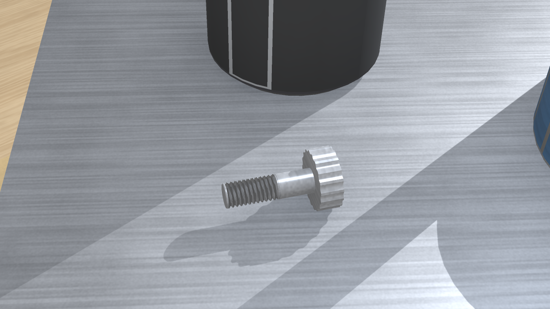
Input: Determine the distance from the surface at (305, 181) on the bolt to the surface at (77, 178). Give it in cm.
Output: 7.4 cm
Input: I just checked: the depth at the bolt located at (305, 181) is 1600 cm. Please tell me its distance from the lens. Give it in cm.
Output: Roughly 23.4 cm. The 1600 cm figure must have the wrong number or unit.
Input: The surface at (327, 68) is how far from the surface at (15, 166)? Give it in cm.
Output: 10.9 cm
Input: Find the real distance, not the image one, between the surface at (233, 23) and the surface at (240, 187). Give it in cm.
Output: 6.5 cm
